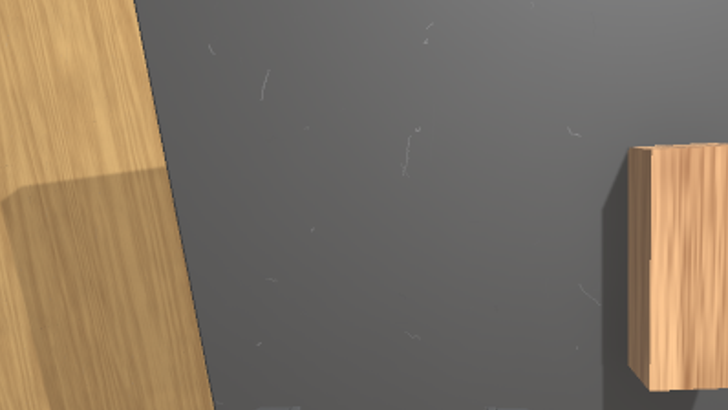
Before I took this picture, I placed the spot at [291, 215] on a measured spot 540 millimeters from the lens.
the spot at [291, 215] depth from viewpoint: 540 millimeters
